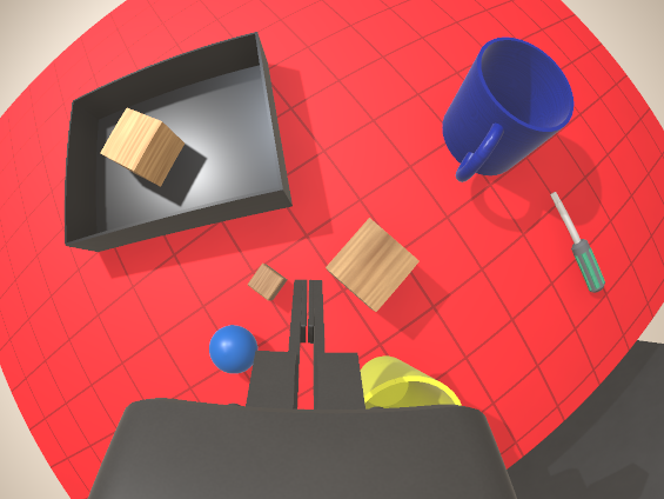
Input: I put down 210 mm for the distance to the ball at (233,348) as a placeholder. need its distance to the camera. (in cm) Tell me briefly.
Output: About 24.1 centimetres from the camera.
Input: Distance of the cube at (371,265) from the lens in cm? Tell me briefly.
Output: About 23.7 centimetres from the camera.
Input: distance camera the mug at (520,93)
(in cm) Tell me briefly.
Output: Roughly 25.7 centimetres from the viewpoint.
